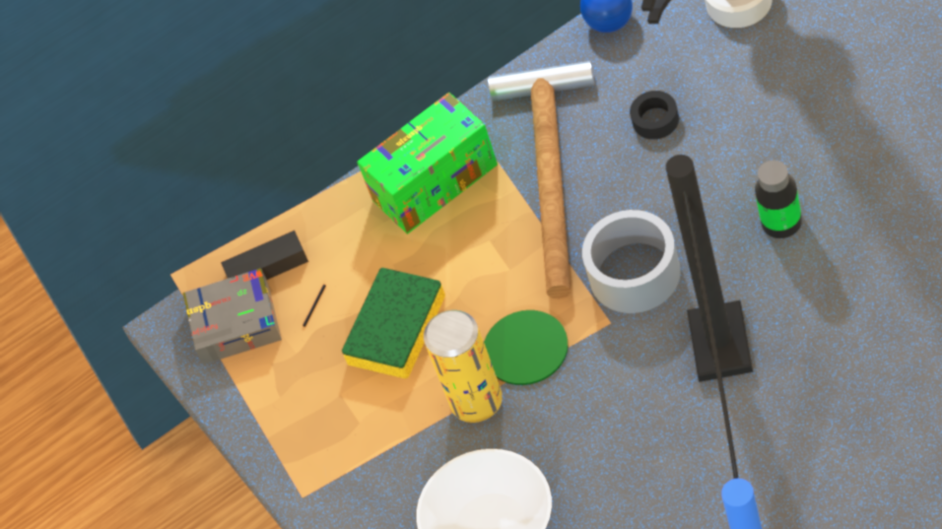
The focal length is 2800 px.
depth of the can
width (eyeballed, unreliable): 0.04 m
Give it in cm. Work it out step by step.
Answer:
Physical size ≈ 5.1 cm
Edge pixels: (438, 376), (488, 356)
Size in the image = √((488 − 438)² + (376 − 356)²) = 54 px
Depth = focal length × physical size ÷ size in the image = 2800 × 5.1 ÷ 54 = 264.4 cm
